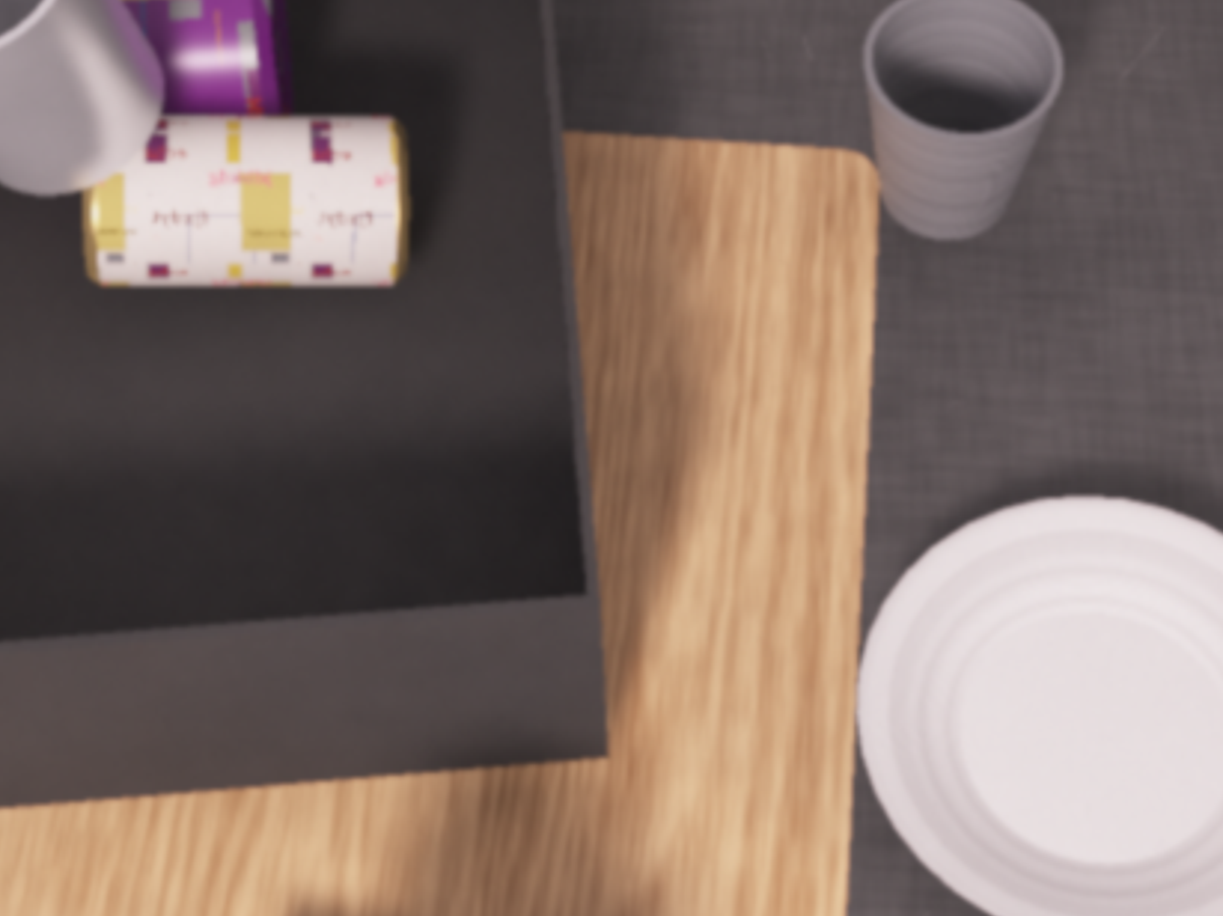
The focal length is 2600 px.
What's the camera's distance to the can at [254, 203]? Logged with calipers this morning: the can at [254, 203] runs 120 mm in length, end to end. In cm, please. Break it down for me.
Physical size ~ 12.0 cm (your figure)
Edge pixels: (84, 200), (406, 200)
Size in pixels = 406 - 84 = 322 px
Distance from the camera = focal length * physical size / size in pixels = 2600 * 12.0 / 322 = 96.9 cm
